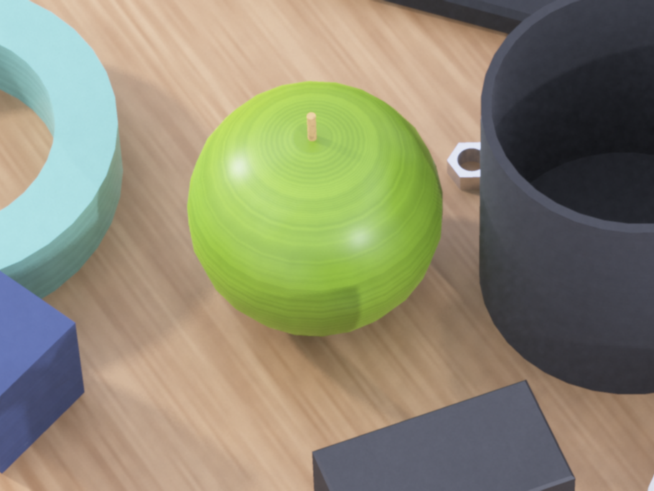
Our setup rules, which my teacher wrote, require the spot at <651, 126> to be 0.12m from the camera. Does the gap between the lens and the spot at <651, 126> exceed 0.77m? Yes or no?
yes
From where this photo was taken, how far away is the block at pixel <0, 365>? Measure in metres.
approximately 1.14m
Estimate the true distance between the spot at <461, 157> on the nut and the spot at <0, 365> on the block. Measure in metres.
approximately 0.166m
